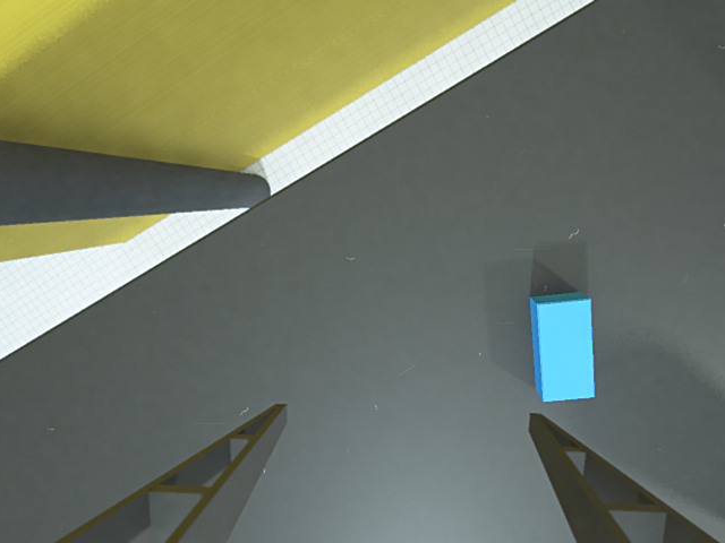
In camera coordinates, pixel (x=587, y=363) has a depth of 244 millimetres.
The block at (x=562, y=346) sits 244 millimetres from the camera.
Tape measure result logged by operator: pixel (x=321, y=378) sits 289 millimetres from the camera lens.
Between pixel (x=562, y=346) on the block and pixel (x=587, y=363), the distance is 19 millimetres.
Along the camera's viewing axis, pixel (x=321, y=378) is 289 millimetres out.
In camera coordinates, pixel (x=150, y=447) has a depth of 316 millimetres.
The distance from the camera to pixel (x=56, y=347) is 311 millimetres.
